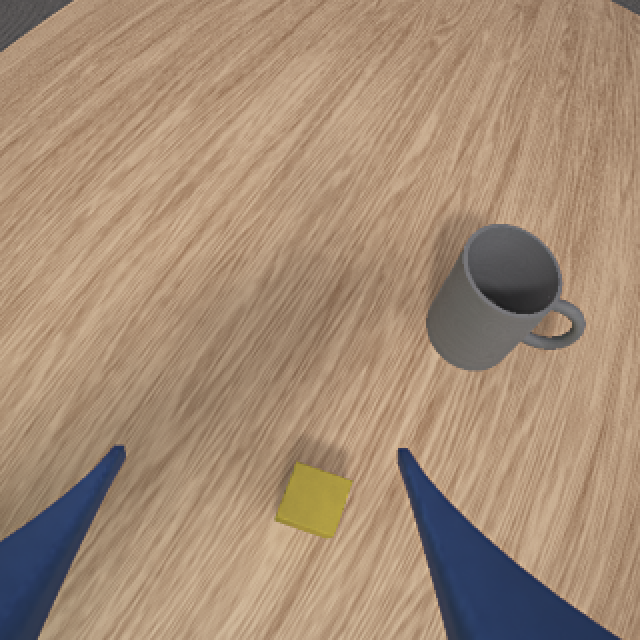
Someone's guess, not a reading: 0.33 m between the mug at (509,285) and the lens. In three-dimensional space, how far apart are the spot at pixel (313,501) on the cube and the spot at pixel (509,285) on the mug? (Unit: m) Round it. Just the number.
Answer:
0.22
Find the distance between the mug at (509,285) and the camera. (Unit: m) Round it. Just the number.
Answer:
0.39
